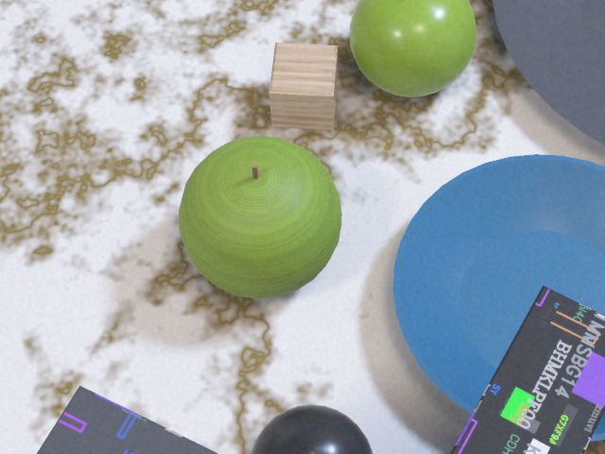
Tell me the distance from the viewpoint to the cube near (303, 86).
60.1 cm
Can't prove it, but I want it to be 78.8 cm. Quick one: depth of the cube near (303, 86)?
60.1 cm
